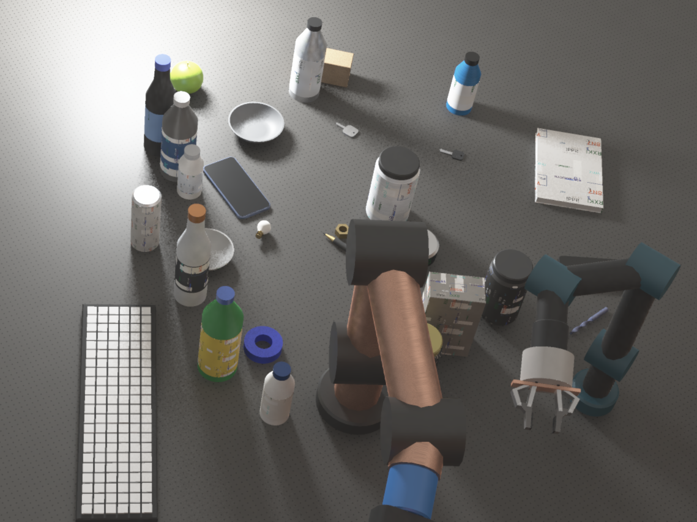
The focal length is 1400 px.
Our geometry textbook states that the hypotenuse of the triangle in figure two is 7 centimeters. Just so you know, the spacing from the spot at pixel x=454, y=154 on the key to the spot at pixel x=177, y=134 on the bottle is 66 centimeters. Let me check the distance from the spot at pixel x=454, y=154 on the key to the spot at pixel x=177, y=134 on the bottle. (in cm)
According to the information above, 66 centimeters.

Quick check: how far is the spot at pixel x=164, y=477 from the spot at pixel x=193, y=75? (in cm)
Straight line: 101 centimeters.

